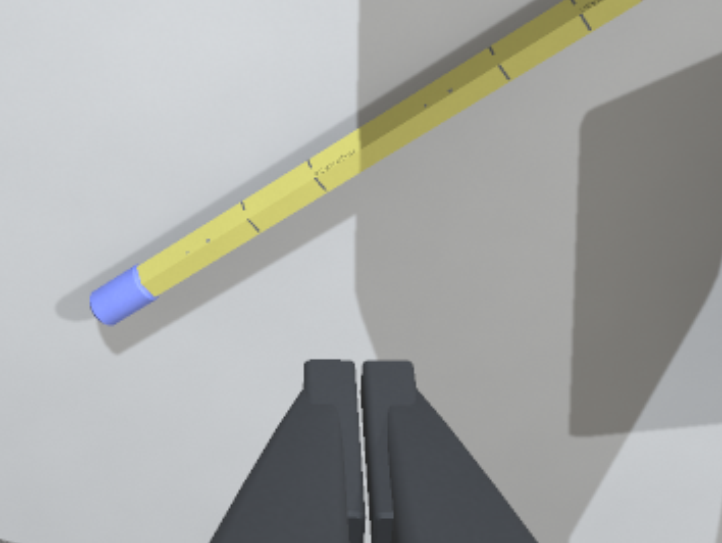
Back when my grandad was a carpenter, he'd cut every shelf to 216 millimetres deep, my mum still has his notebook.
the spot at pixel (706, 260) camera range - 234 millimetres
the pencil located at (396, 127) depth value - 198 millimetres
